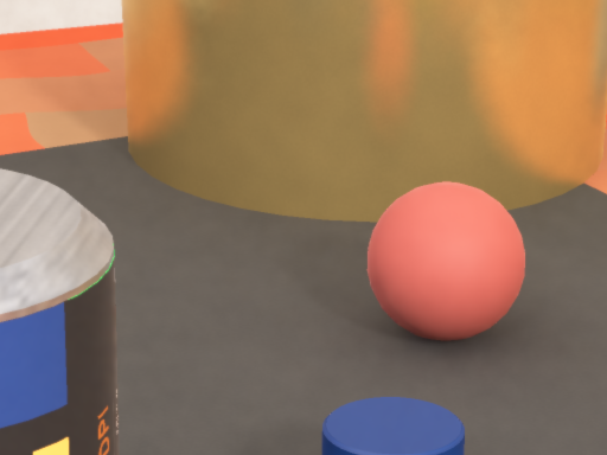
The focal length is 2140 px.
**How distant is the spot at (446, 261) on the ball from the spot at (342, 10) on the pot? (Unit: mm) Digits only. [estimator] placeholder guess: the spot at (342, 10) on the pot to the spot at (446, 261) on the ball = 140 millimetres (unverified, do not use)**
120

